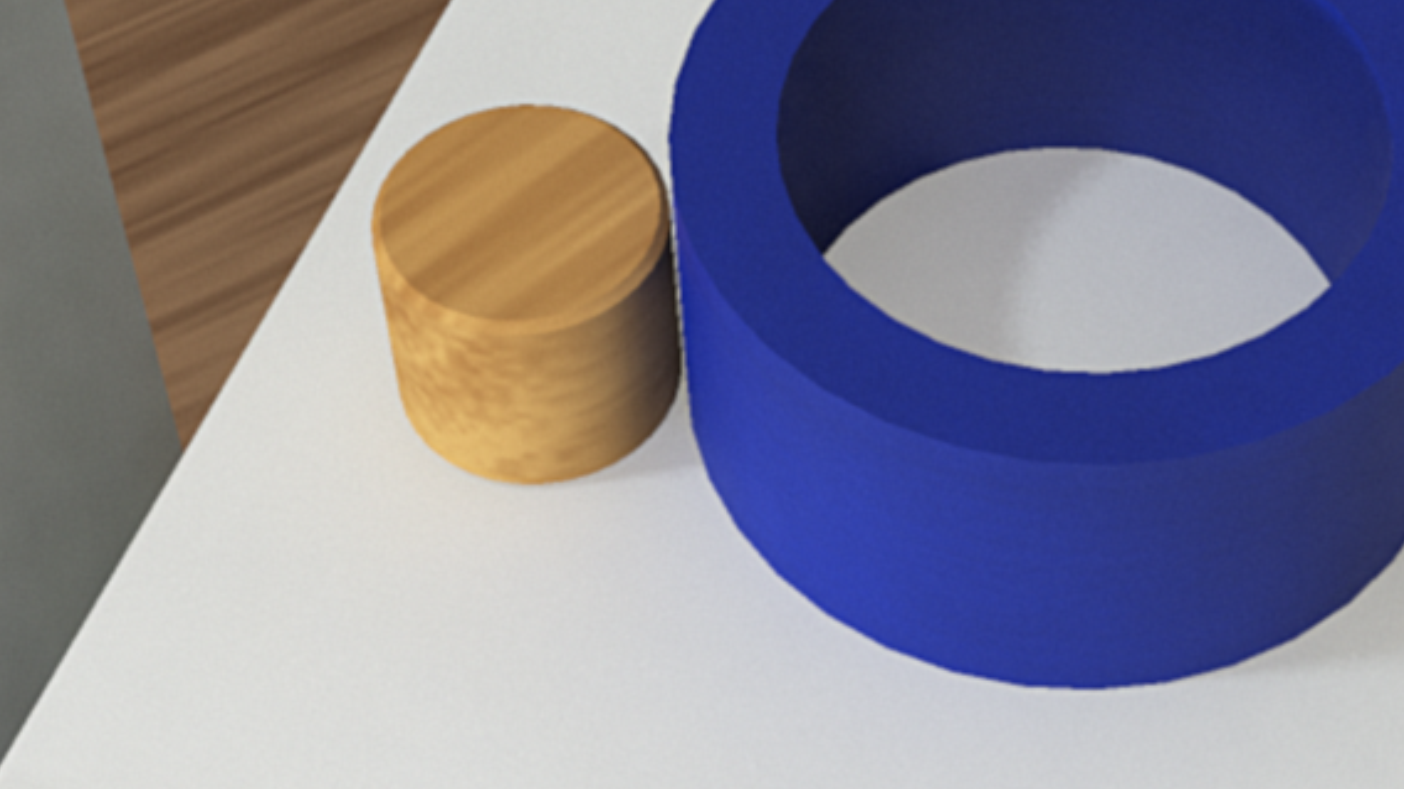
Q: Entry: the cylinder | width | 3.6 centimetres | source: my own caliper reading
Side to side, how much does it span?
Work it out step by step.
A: Real span = 3.6 cm (as stated)
There's nothing to calculate: the width is 3.6 cm.
